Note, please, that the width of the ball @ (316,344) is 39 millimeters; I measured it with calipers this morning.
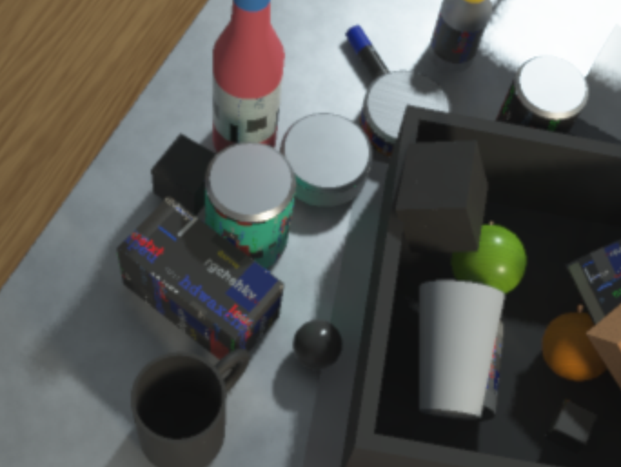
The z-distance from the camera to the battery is 1014 millimeters.
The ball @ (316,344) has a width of 39 millimeters.
